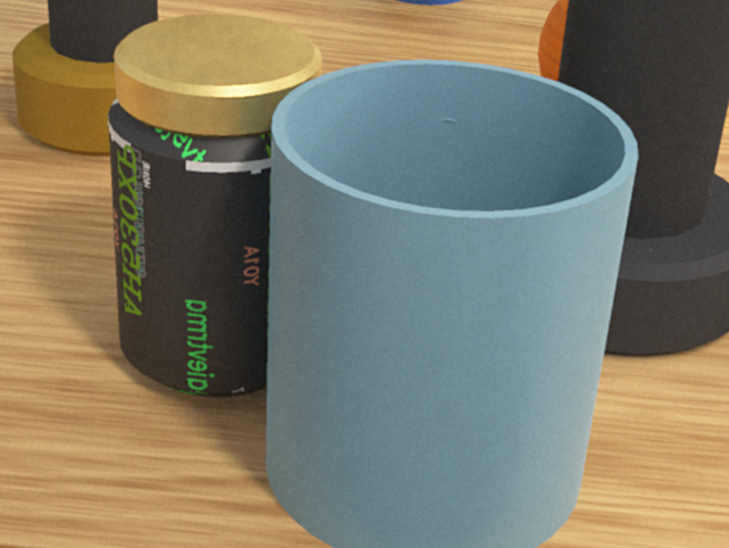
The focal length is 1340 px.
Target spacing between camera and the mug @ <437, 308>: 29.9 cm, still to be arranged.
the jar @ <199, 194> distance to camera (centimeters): 36.1
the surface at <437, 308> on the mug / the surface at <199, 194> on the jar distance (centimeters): 8.9
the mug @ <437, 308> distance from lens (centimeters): 30.3
